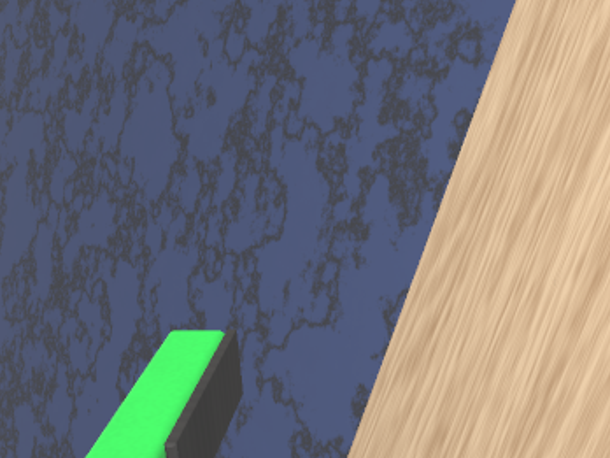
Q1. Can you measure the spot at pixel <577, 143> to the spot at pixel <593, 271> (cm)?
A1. 5.2 centimeters

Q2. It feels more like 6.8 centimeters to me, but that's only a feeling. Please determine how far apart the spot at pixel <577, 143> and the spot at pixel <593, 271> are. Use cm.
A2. 5.2 centimeters

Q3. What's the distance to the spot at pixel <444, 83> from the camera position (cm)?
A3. 149.9 centimeters

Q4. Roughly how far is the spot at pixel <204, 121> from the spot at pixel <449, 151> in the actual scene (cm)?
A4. 76.2 centimeters

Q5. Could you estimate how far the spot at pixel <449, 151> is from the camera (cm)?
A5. 147.8 centimeters

